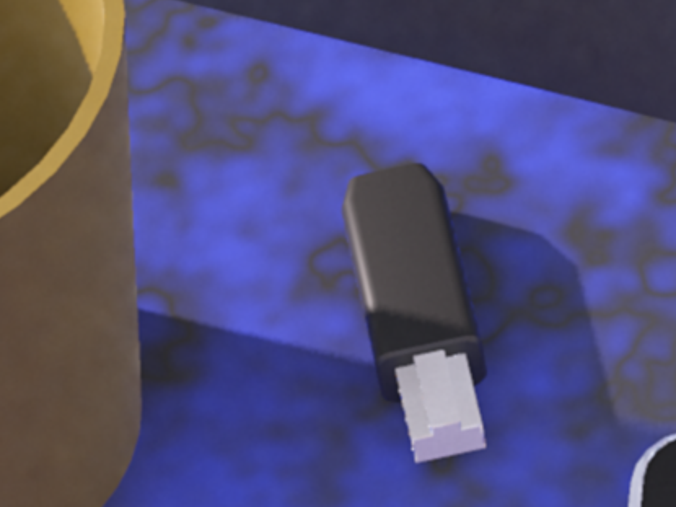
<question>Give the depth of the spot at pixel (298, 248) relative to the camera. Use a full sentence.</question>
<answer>The spot at pixel (298, 248) is at a depth of 766 mm.</answer>
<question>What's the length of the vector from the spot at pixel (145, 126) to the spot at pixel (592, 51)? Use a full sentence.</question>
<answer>The vector from the spot at pixel (145, 126) to the spot at pixel (592, 51) has a length of 81 mm.</answer>
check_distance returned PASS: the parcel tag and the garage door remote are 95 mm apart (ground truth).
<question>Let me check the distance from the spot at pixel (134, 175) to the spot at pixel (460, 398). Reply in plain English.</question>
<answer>Straight-line distance, the spot at pixel (134, 175) to the spot at pixel (460, 398): 84 mm.</answer>
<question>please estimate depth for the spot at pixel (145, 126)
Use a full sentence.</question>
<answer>The range from the camera to the spot at pixel (145, 126) is 787 mm.</answer>
